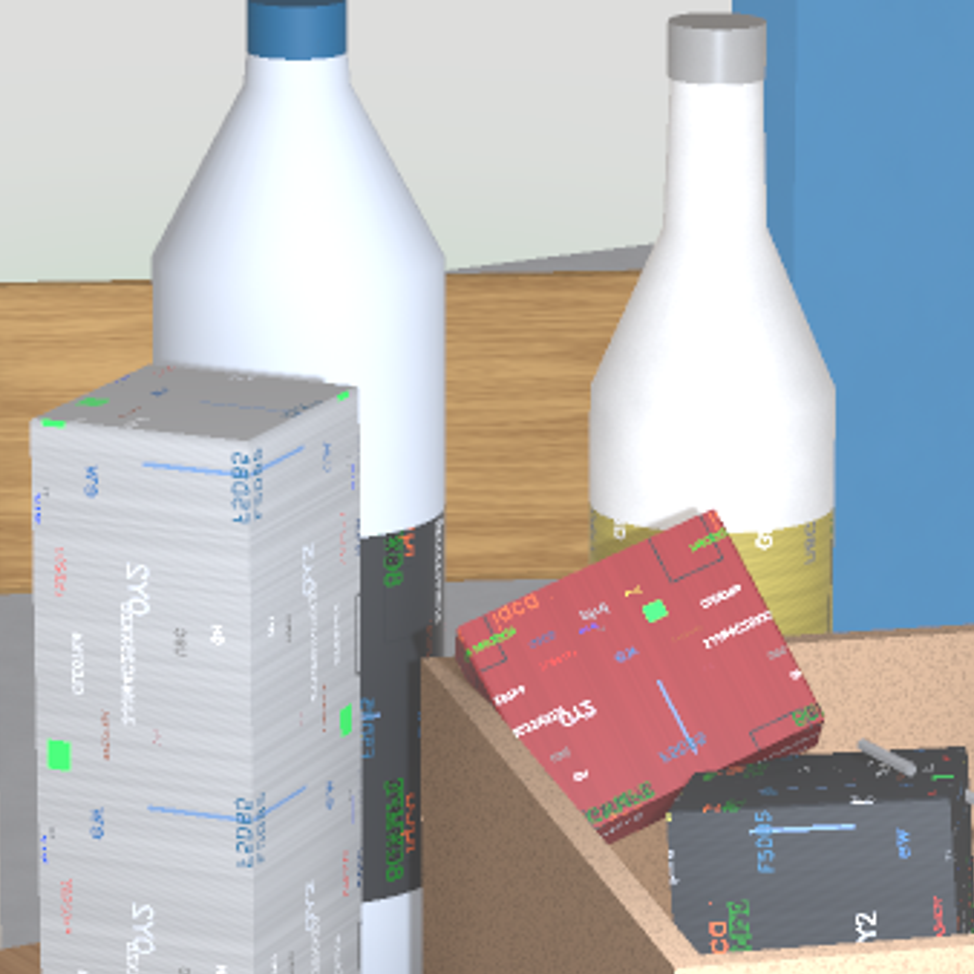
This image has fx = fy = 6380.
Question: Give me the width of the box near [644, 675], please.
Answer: approximately 0.08 m

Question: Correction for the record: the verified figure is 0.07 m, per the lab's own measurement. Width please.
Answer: 0.07 m

